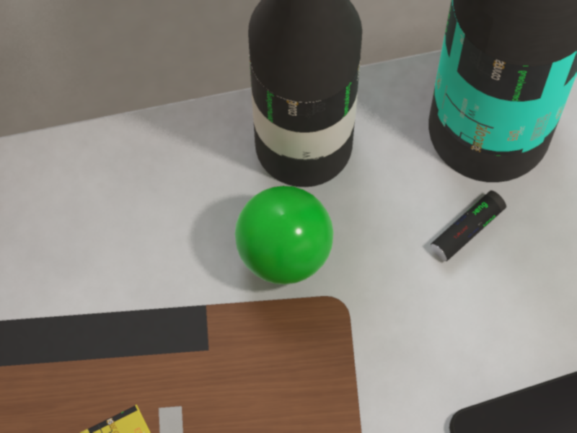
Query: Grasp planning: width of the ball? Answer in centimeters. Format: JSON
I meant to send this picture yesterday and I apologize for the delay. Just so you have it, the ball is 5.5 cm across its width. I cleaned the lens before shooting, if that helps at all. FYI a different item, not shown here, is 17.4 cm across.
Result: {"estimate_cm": 5.5}
